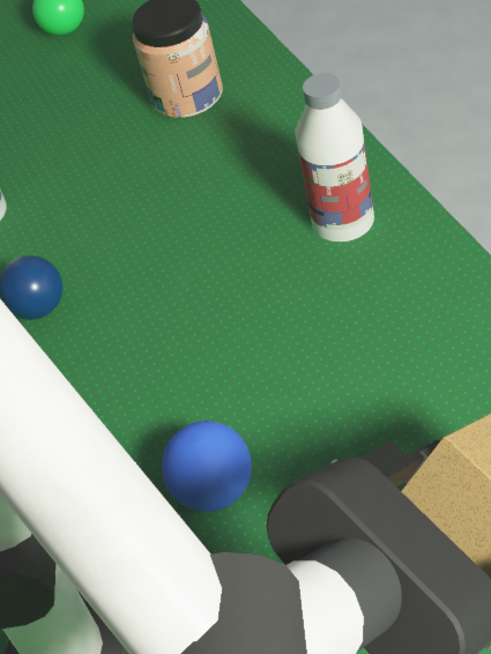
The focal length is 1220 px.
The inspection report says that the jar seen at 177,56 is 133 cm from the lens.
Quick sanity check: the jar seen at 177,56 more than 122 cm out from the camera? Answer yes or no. Yes.
